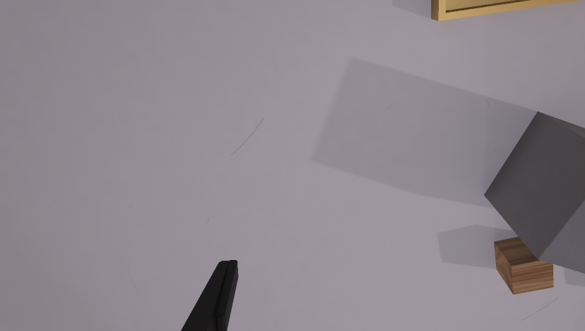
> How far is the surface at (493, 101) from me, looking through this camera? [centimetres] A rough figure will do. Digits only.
22
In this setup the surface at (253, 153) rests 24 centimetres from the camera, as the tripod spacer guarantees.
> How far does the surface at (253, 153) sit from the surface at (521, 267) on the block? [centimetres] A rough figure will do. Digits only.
18
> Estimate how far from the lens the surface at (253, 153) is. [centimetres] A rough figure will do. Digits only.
24
